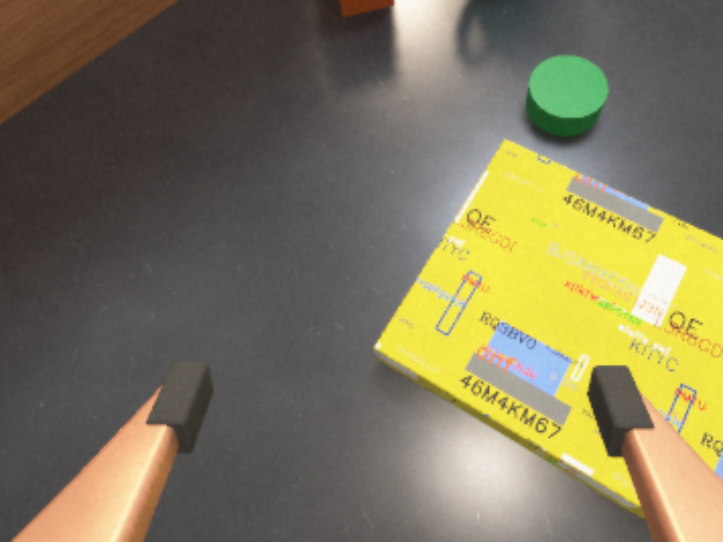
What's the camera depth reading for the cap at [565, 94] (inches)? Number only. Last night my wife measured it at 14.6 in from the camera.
14.6
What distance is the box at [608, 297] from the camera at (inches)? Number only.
12.5
